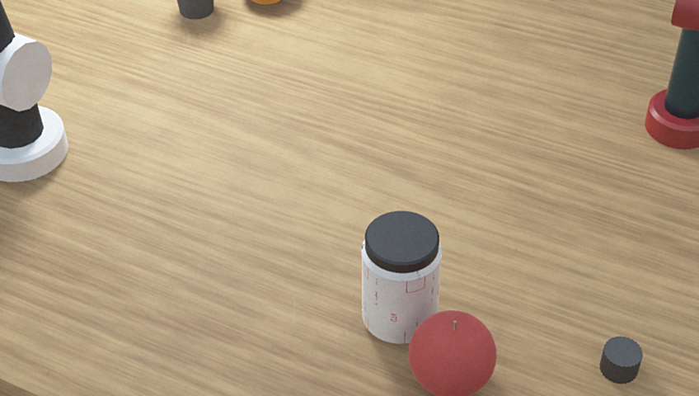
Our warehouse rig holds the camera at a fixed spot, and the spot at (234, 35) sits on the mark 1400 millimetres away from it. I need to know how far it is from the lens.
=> 1400 millimetres
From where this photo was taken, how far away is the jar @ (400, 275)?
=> 971 millimetres
